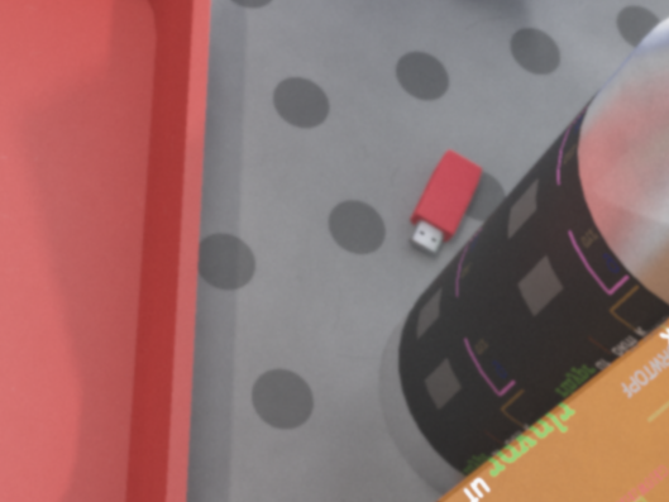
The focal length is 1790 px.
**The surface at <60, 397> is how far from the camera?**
It's about 429 millimeters away.

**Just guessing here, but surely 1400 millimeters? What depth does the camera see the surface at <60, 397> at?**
I'd say 429 millimeters.

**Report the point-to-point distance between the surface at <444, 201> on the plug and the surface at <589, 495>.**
I'd say 205 millimeters.

